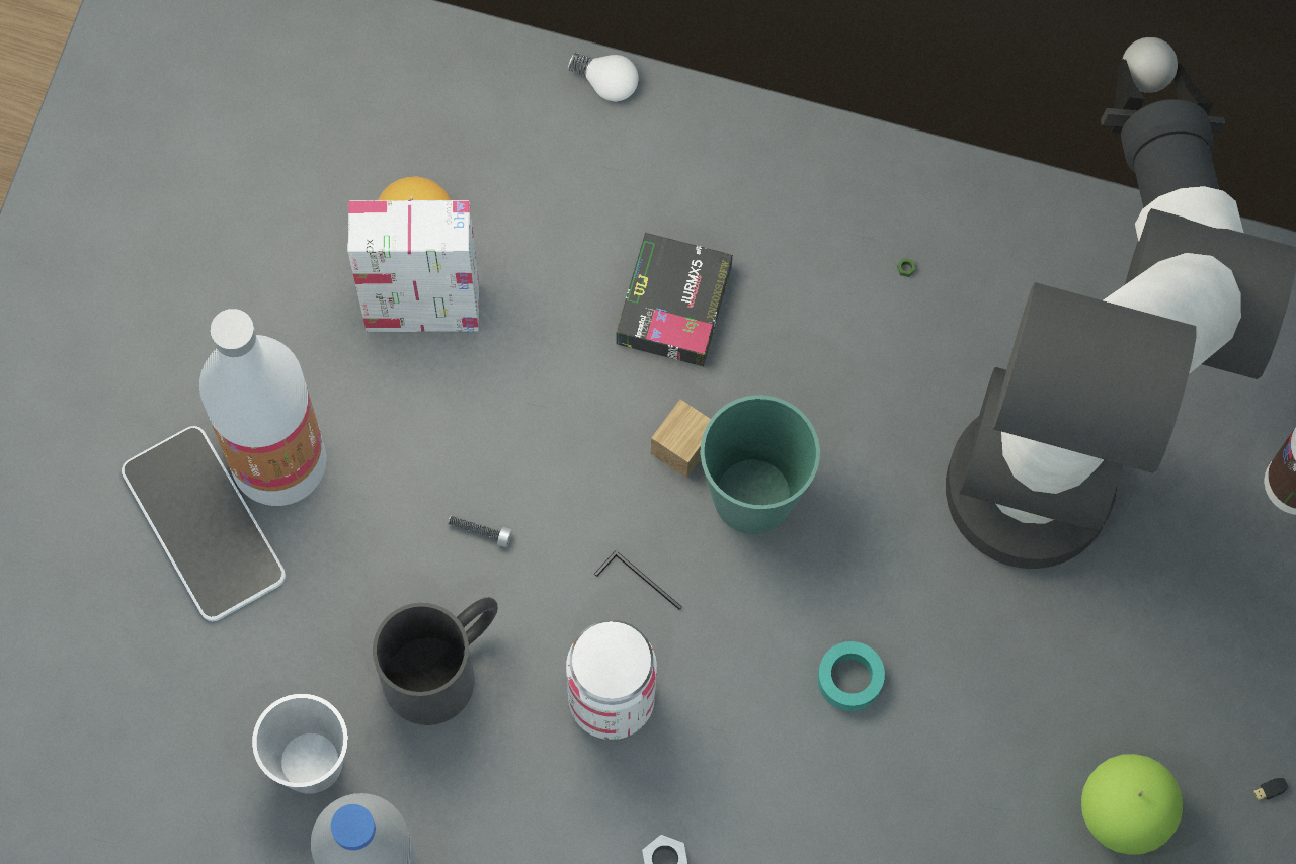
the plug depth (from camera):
224cm
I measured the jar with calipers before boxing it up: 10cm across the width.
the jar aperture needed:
10cm
